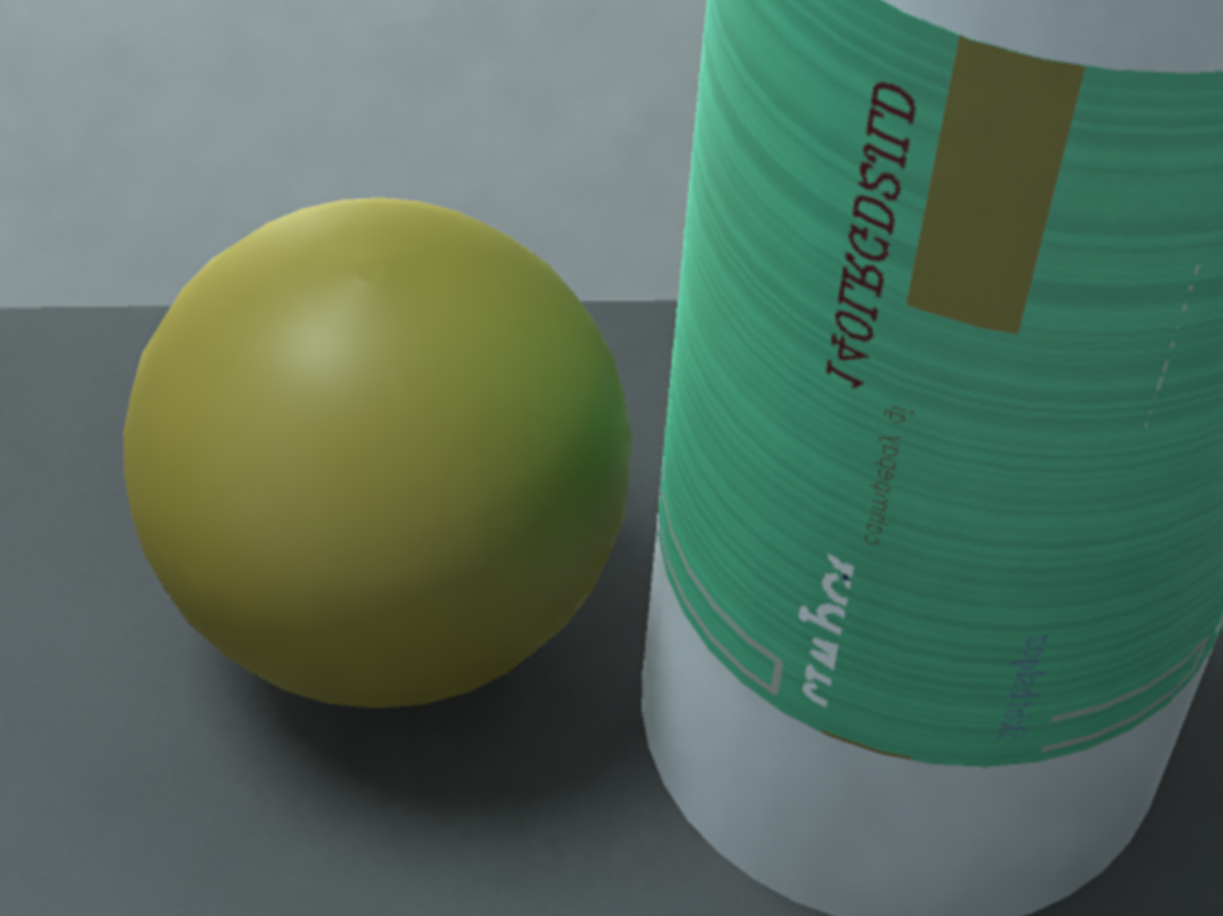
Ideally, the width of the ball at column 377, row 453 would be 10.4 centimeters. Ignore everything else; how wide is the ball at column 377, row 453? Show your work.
Depth ≈ 33.1 cm
Opposite edges: (167, 593), (588, 313)
Apparent span = √((588 - 167)² + (593 - 313)²) = 506 px
Focal length ≈ 2470 px
Physical span = depth · apparent span / focal length = 33.1 · 506 / 2470 = 6.8 cm
